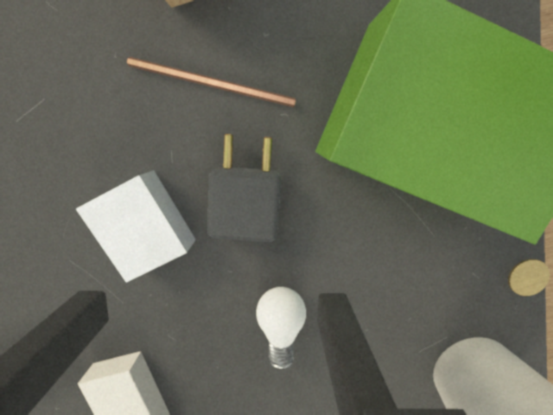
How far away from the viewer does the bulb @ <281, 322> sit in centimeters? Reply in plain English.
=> 16 cm.
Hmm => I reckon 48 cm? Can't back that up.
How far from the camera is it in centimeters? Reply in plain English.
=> It's roughly 16 cm from the lens.
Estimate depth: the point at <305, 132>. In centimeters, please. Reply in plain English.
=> Approximately 16 cm.
